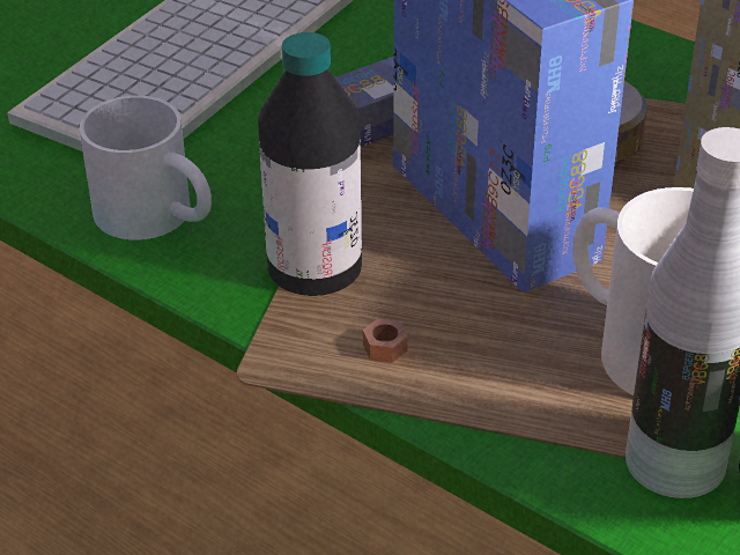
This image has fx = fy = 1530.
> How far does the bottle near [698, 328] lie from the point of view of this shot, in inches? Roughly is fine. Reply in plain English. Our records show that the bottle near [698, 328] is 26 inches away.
It's 26 inches.
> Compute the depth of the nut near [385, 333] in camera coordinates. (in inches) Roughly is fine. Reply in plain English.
That's 32 inches.
